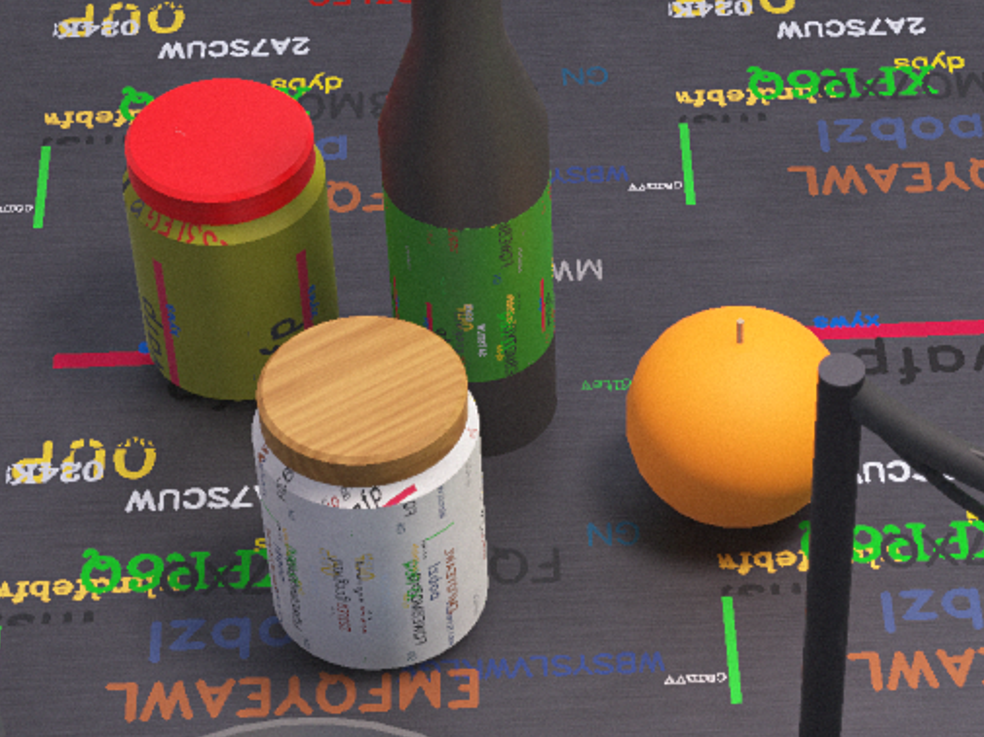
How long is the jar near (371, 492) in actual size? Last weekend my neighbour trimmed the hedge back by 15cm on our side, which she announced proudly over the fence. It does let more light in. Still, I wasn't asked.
12cm
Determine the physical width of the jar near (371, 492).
7cm
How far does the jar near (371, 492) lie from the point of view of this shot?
110cm
